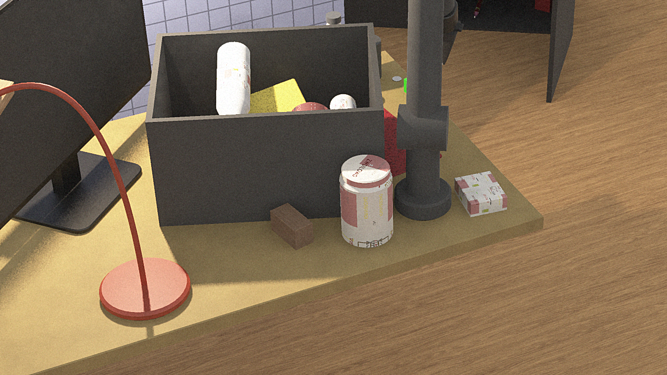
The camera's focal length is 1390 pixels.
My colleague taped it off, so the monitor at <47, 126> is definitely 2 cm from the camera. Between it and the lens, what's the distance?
2 cm can't be right. It looks like about 240 cm.
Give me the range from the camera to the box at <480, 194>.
I'd estimate 245 cm.
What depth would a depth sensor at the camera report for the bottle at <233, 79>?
I'd say 247 cm.
